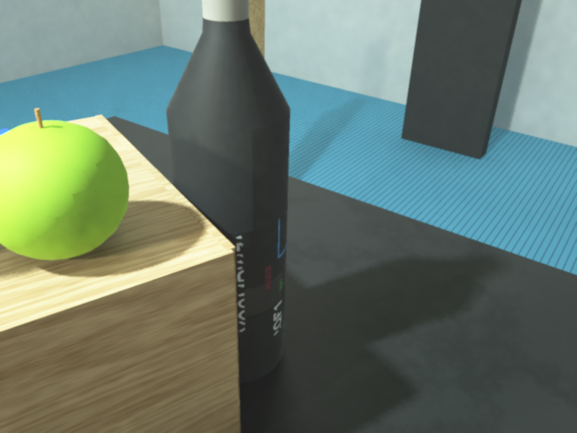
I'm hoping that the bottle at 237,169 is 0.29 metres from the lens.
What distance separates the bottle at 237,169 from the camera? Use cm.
36.2 centimetres
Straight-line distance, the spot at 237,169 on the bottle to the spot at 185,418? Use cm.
16.9 centimetres
